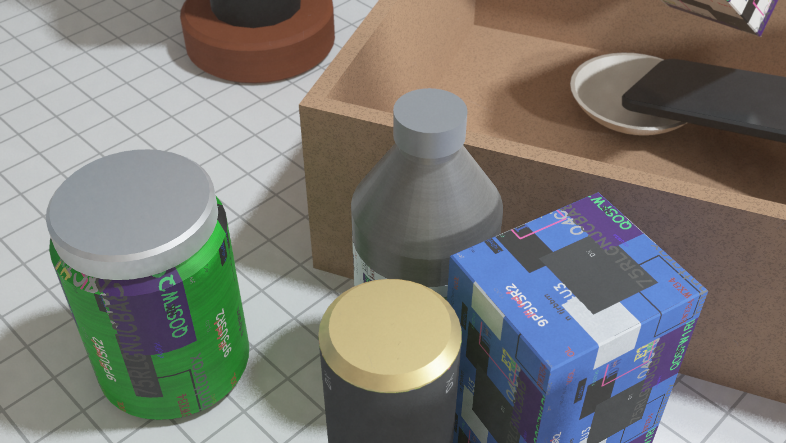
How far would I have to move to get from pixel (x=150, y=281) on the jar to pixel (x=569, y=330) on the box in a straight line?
180 mm
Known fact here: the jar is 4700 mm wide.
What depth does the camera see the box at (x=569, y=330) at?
327 mm
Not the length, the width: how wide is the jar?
4700 mm can't be right. It looks like about 77 mm.
